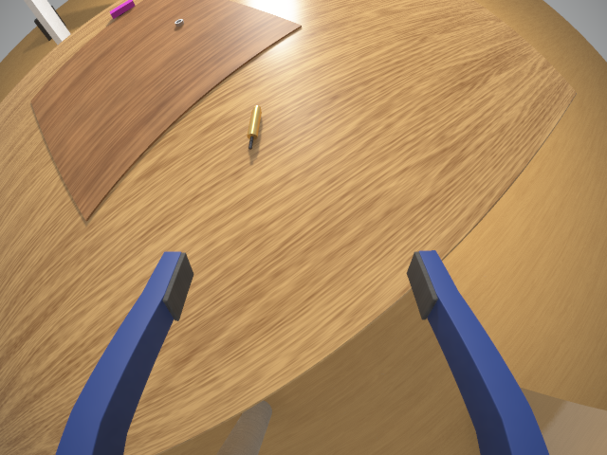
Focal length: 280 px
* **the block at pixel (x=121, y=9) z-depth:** 0.35 meters.
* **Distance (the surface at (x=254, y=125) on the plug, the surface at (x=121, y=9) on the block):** 0.48 meters.
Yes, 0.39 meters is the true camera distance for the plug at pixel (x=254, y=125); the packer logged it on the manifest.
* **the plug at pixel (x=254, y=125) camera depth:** 0.39 meters.
